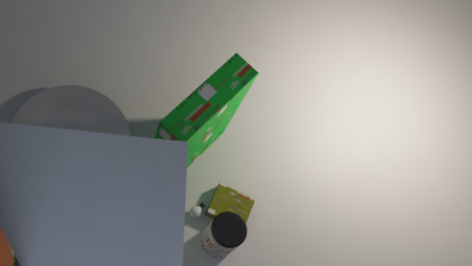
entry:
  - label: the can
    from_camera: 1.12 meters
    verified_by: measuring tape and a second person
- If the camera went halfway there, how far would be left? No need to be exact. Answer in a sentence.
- Going by the figure you gave, it's 0.56 meters.
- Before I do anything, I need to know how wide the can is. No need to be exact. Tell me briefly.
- 0.07 meters
